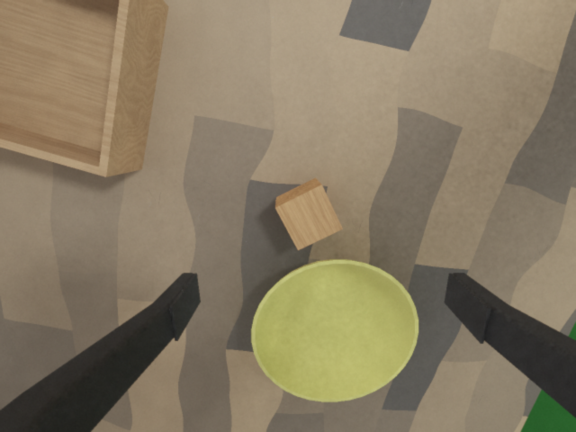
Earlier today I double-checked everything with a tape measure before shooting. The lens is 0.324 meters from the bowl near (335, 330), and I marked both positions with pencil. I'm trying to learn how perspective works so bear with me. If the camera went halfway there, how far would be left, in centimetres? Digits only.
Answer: 16.2
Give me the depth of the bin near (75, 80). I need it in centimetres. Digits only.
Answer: 24.7
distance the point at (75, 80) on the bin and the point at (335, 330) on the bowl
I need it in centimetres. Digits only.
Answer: 36.8
